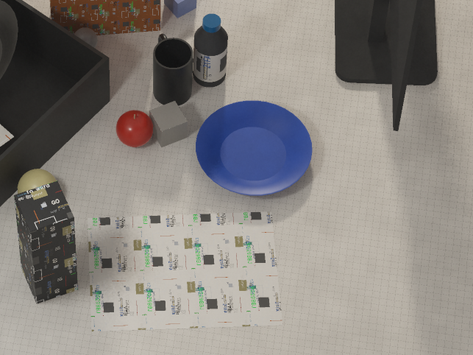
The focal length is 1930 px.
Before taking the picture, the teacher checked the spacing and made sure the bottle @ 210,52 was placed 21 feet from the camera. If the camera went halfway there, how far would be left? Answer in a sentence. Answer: That comes to 10.5 feet.
